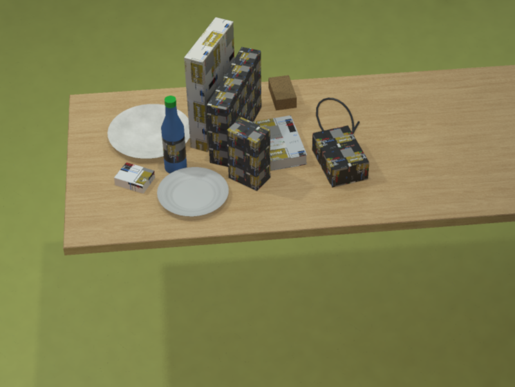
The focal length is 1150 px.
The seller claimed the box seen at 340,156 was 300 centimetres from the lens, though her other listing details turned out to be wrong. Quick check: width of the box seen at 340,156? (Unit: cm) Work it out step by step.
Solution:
Distance from the camera ≈ 303.5 cm
Edge pixels: (320, 166), (359, 145)
Apparent span = sqrt((359 - 320)^2 + (166 - 145)^2) = 44 px
True span = distance from the camera * apparent span / focal length = 303.5 * 44 / 1150 = 11.6 cm
